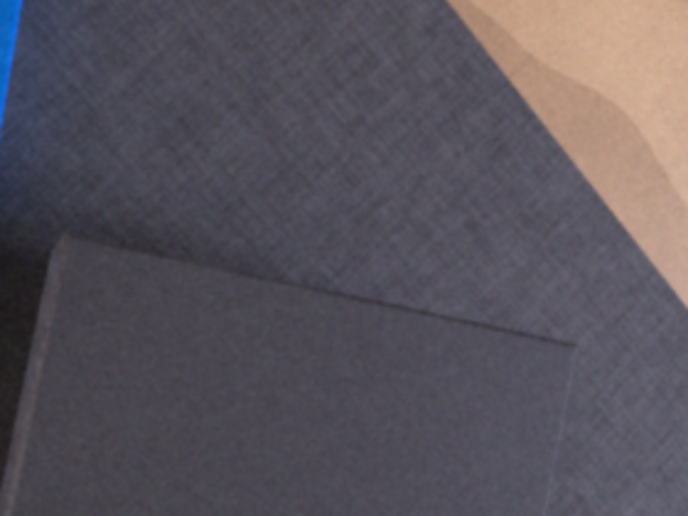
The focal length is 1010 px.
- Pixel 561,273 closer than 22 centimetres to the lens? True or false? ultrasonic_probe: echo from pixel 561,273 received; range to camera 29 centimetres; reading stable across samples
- false
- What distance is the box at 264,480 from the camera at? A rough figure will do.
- The camera is 17 centimetres from the box at 264,480.
